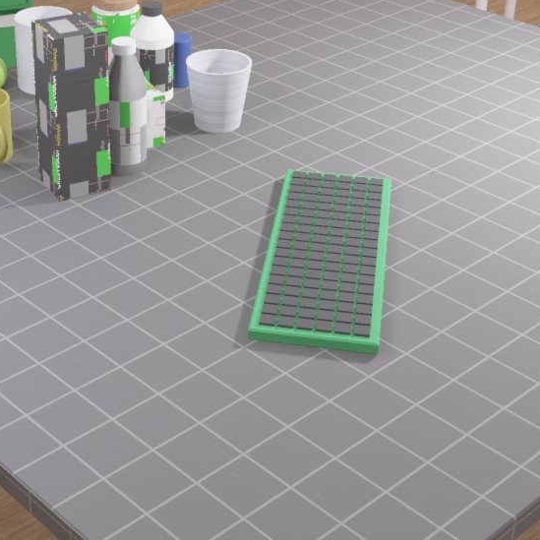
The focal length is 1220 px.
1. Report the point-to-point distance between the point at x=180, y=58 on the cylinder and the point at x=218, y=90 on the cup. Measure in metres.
0.17 m.
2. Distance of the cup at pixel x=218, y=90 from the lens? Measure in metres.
1.62 m.
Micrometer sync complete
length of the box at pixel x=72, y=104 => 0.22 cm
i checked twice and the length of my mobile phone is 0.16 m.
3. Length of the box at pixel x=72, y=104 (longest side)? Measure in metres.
It looks closer to 0.22 m, so I'd double-check that 0.22 cm.
